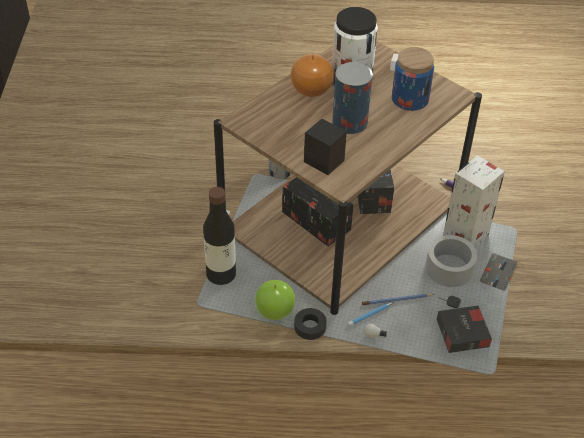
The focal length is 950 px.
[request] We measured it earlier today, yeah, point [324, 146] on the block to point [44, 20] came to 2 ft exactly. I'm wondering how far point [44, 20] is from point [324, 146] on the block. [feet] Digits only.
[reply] 2
